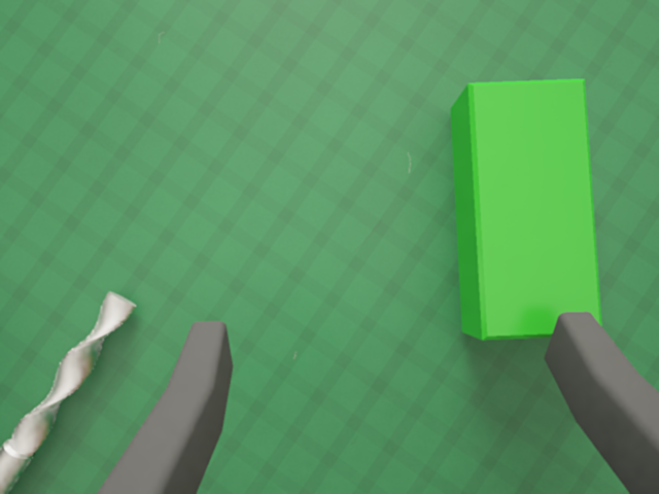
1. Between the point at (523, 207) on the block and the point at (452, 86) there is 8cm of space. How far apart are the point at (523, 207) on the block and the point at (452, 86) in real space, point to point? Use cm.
8 cm
